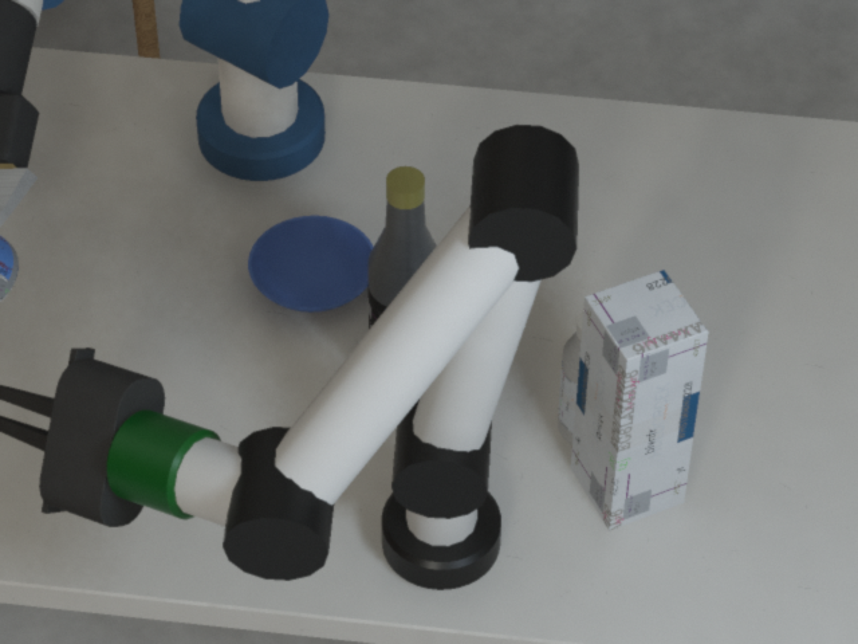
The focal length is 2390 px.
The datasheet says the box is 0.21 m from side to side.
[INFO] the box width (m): 0.21
